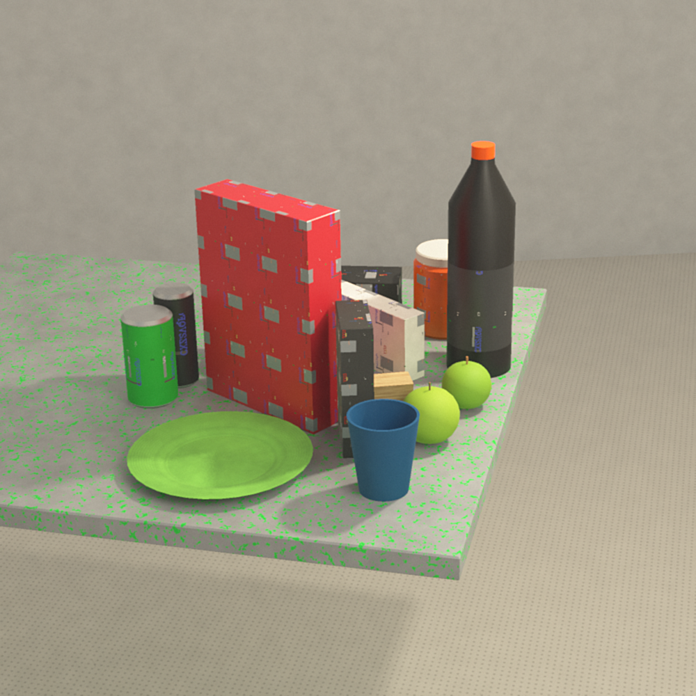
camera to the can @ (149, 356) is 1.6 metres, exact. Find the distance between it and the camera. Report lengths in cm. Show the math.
Depth = 160.0 cm (given)
No estimate is needed, so the answer is 160.0 cm.
